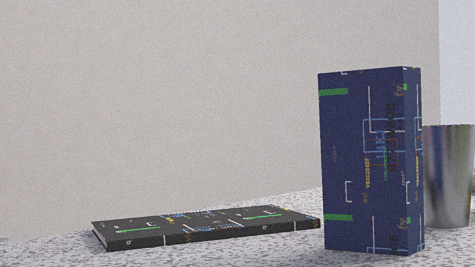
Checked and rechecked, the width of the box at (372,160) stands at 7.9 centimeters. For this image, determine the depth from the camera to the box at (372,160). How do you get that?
Real size ≈ 7.9 cm (given)
Opposite edges: (321, 163), (422, 160)
Apparent size = √((422 − 321)² + (163 − 160)²) = 101 px
Focal length ≈ 660 px
Distance from the camera = focal length × real size / apparent size = 660 × 7.9 / 101 = 51.6 cm
